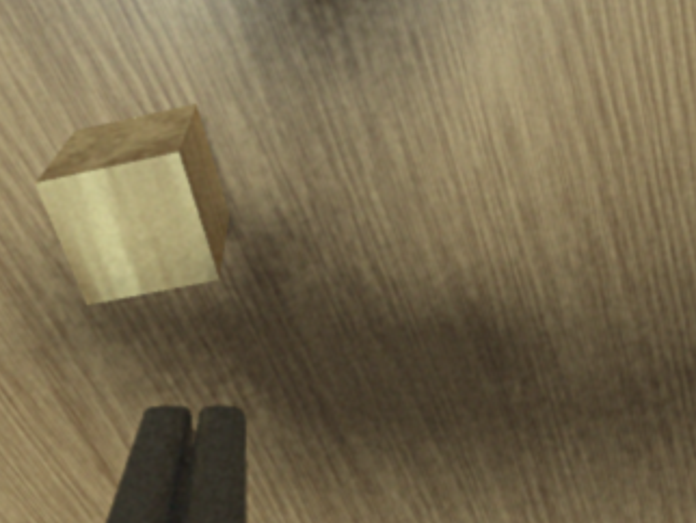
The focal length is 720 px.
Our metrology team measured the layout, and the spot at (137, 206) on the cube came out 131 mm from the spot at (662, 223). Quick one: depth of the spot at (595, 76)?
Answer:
approx. 168 mm
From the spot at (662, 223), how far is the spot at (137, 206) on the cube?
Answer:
131 mm
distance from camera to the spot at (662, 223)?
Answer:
approx. 190 mm
